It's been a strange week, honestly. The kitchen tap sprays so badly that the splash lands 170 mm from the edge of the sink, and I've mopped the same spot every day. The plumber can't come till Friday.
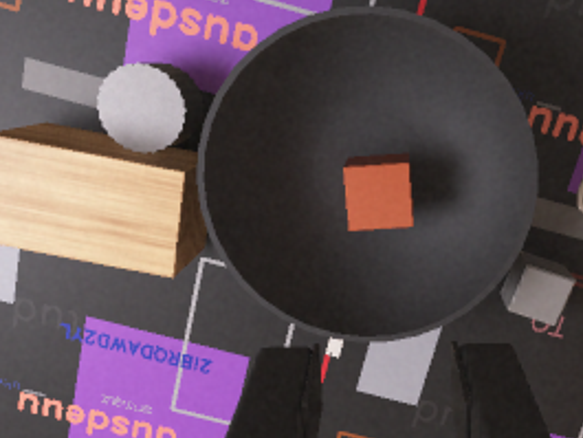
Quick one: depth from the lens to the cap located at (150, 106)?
Approximately 294 mm.
